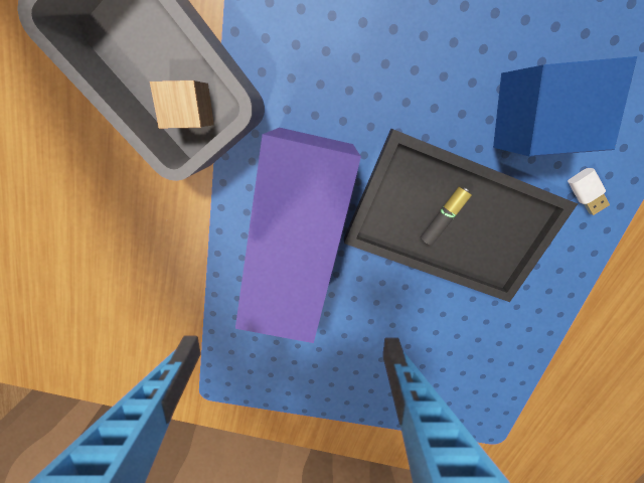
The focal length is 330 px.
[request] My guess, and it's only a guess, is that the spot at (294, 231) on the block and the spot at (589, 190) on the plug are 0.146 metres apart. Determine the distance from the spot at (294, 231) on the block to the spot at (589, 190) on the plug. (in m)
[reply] Roughly 0.203 metres
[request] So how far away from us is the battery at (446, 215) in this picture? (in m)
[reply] Roughly 0.228 metres
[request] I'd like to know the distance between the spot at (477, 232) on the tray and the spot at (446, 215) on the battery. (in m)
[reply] Roughly 0.034 metres
